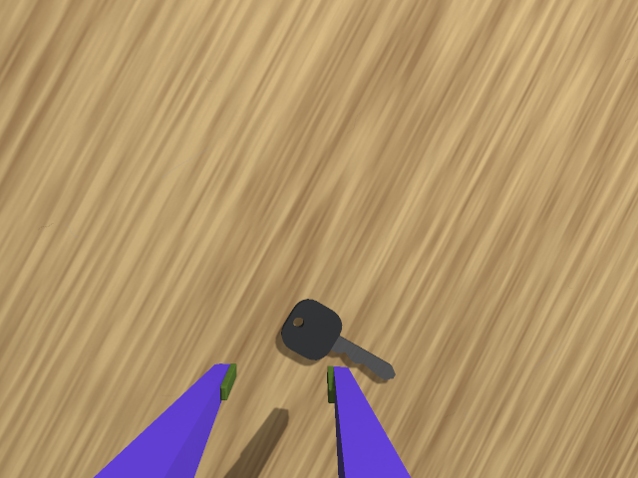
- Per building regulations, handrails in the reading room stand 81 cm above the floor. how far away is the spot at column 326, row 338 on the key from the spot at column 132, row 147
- They're about 9 cm apart.
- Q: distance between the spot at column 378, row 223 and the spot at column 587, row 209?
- They're about 9 cm apart.
